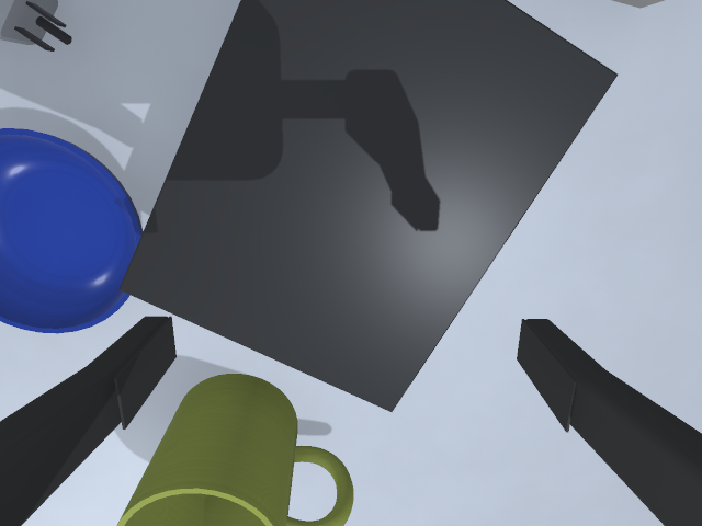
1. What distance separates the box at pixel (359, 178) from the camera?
Roughly 7.1 in
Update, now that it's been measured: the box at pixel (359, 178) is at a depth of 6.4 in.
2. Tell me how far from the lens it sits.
6.4 in
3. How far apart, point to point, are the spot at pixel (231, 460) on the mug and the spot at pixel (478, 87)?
Roughly 7.3 in
